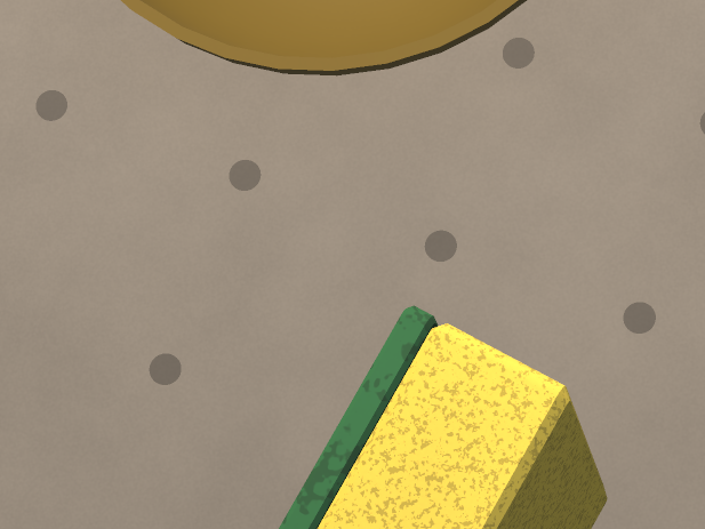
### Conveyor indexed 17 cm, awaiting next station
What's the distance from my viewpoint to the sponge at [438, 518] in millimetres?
1012 millimetres

